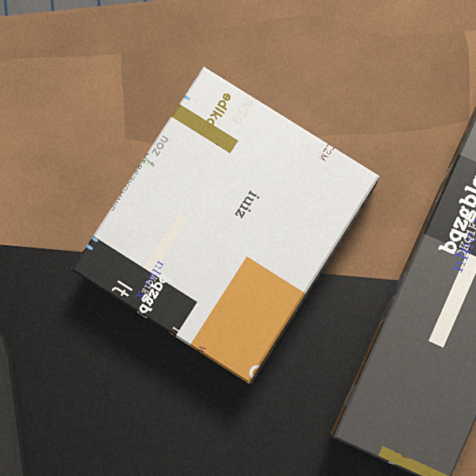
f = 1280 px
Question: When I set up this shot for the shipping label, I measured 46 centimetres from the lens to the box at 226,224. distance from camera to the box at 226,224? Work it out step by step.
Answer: Depth ≈ 46.0 cm (as stated)
Answer: 46.0 cm
